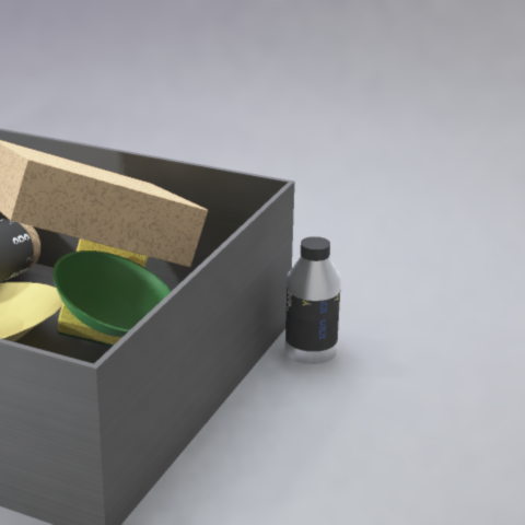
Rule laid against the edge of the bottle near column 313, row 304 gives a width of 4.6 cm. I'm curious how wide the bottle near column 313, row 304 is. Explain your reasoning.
Physical size = 4.6 cm (given)
No estimate is needed, so the answer is 4.6 cm.
